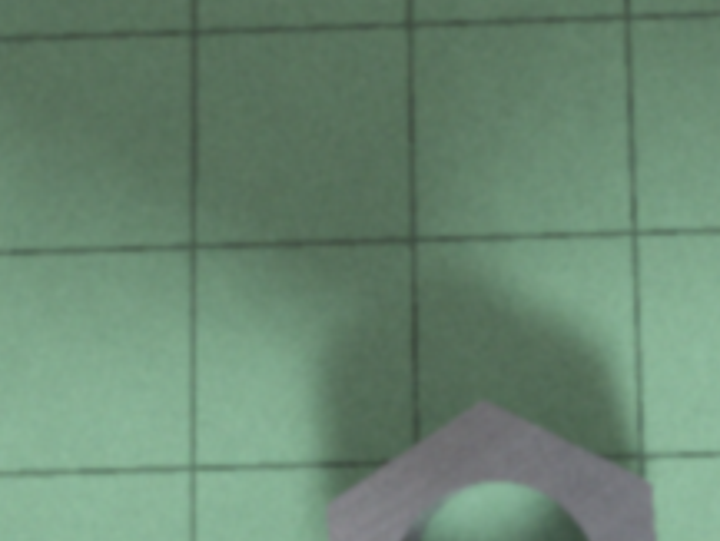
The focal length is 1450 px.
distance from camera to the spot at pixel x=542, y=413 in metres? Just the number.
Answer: 0.158
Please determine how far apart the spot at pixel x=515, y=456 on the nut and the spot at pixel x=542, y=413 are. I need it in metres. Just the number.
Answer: 0.018
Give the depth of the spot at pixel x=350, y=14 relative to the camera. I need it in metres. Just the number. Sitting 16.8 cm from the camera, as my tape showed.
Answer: 0.168
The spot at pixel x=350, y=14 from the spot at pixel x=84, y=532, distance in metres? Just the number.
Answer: 0.065
